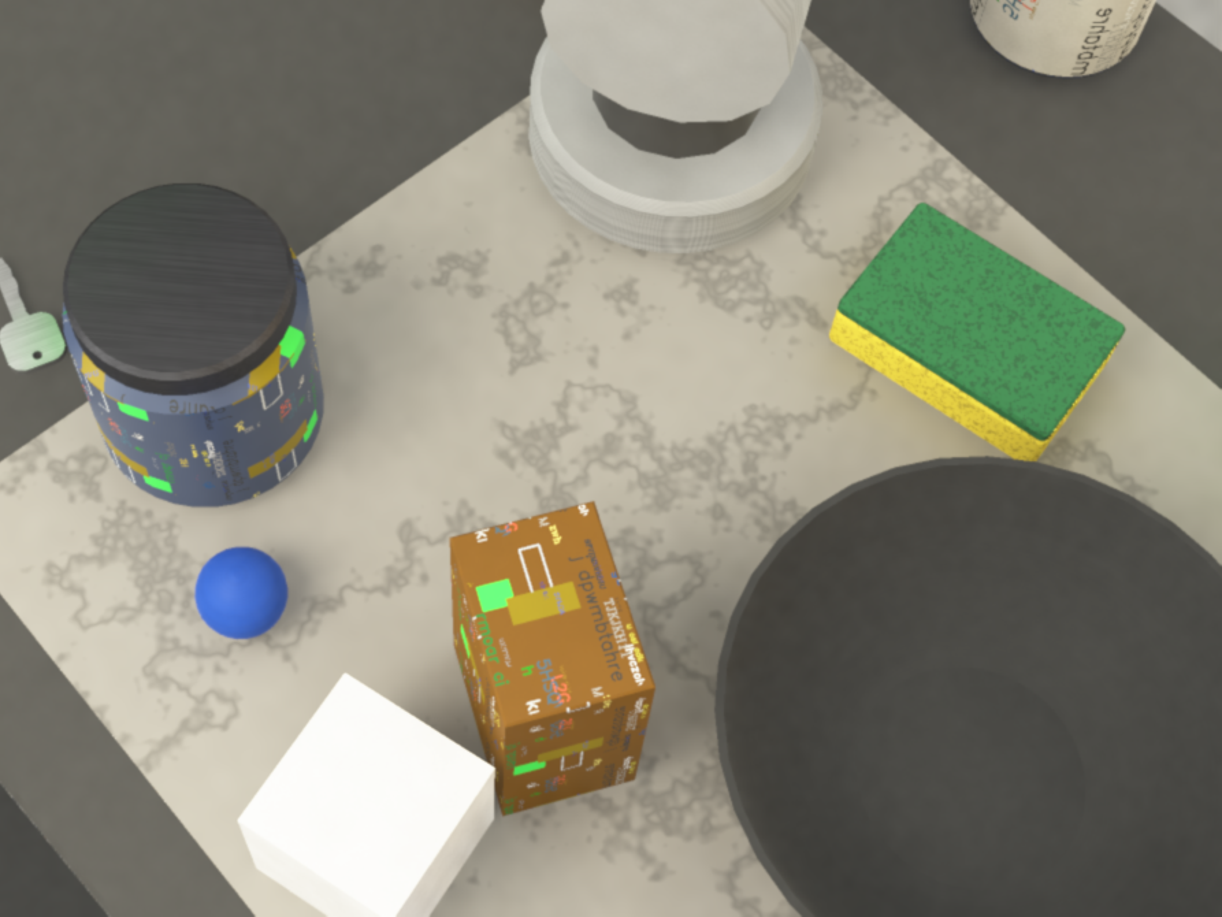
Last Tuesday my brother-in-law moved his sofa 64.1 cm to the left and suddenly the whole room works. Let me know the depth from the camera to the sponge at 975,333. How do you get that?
Physical size ~ 6.5 cm
Opposite edges: (928, 401), (1018, 261)
Size in pixels = sqrt((1018 - 928)**2 + (401 - 261)**2) = 166 px
Focal length ~ 1990 px
Distance from the camera = focal length * physical size / size in pixels = 1990 * 6.5 / 166 = 77.9 cm
